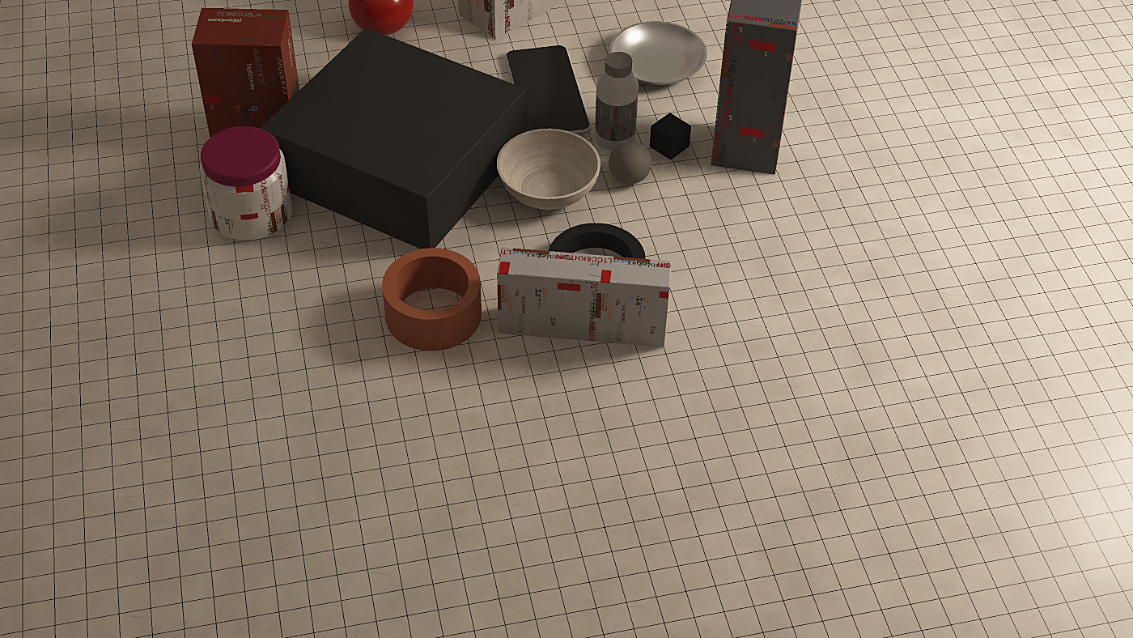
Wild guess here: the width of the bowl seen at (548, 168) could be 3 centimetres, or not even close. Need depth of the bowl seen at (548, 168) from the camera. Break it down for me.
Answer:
True size ≈ 11.2 cm
Endpoints: (498, 169), (599, 169)
Apparent size = 599 - 498 = 101 px
Focal length ≈ 1620 px
Distance from the camera = focal length * true size / apparent size = 1620 * 11.2 / 101 = 179.6 cm
